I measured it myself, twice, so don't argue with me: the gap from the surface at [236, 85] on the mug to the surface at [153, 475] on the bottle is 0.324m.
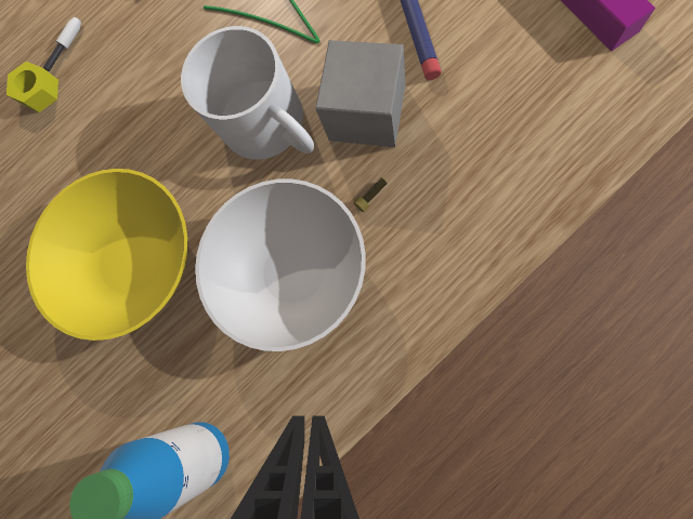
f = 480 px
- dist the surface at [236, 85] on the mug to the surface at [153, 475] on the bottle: 0.324m
